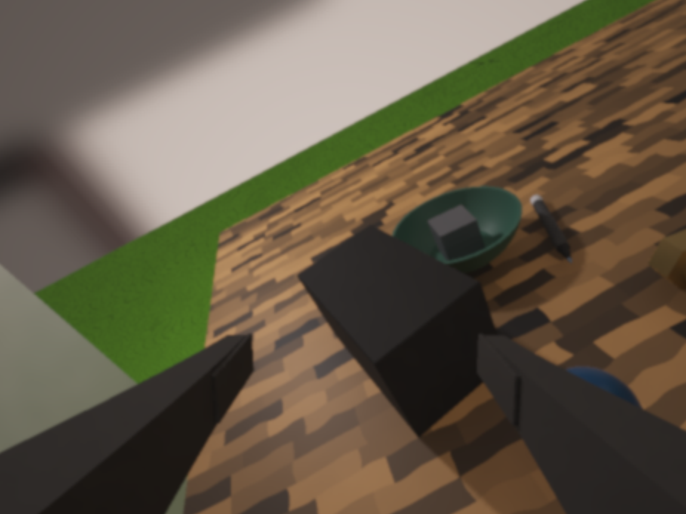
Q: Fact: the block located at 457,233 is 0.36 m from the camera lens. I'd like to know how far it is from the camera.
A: 0.36 m
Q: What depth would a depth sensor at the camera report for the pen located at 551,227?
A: 0.35 m
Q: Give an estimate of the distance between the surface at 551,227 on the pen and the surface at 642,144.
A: 0.17 m
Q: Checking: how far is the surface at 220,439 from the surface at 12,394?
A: 0.5 m
